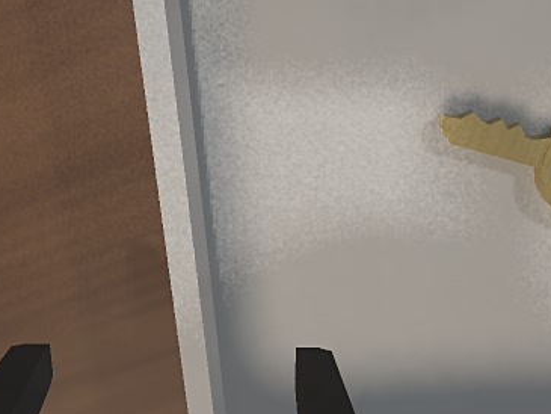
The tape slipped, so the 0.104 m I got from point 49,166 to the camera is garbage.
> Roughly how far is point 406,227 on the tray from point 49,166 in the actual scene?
0.073 m
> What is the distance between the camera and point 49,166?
0.143 m
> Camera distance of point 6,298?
0.154 m
